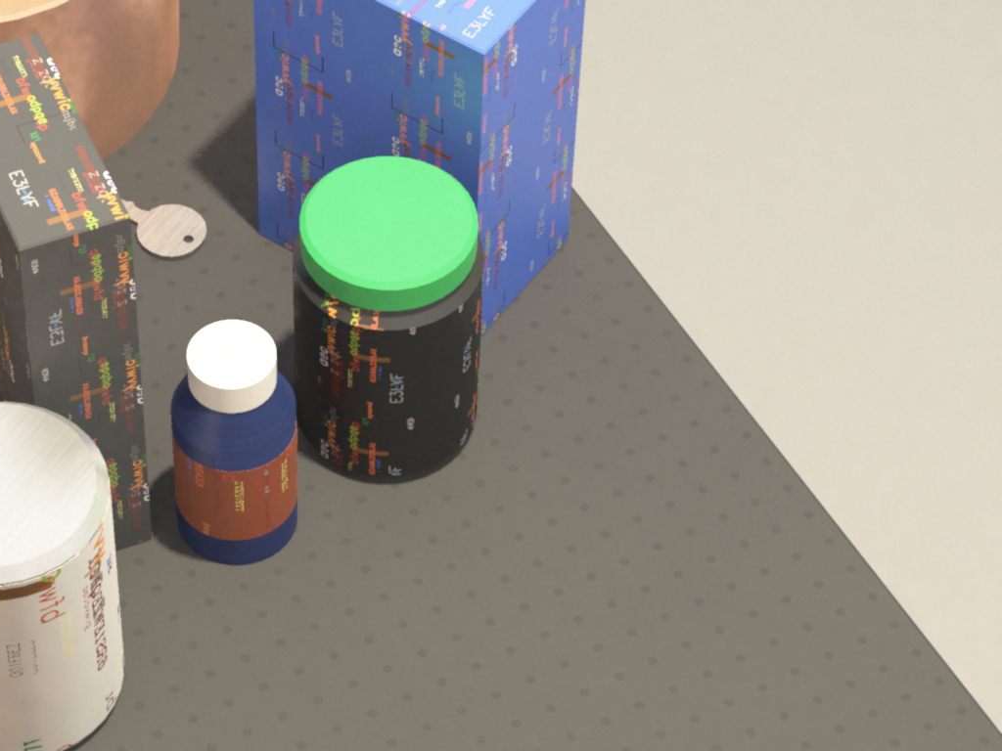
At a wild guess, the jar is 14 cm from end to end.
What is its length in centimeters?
Estimated 12 cm.
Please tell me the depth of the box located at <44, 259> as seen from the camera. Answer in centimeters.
117 cm.
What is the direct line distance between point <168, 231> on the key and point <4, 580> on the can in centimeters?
roughly 26 cm
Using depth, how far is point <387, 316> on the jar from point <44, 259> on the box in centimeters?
About 14 cm, straight-line.
